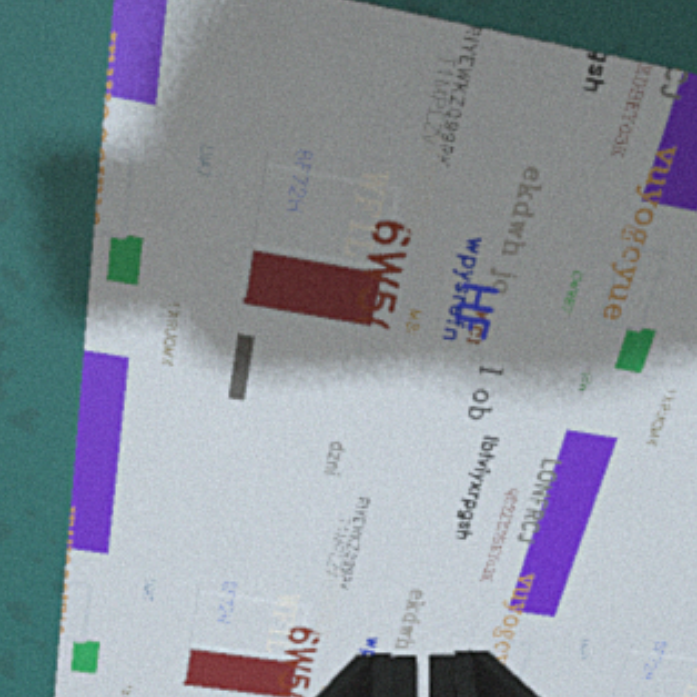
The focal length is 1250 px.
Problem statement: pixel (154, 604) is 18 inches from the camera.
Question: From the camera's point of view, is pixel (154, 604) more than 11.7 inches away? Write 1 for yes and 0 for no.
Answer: 1

